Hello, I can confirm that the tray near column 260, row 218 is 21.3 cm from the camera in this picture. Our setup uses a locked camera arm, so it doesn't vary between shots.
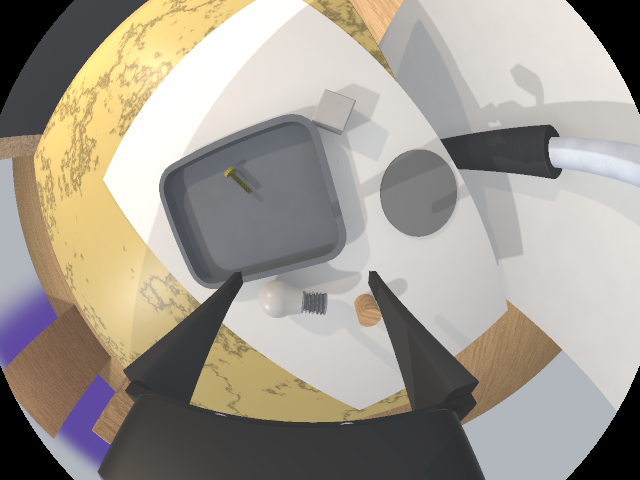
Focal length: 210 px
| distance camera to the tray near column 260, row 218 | 21.3 cm |
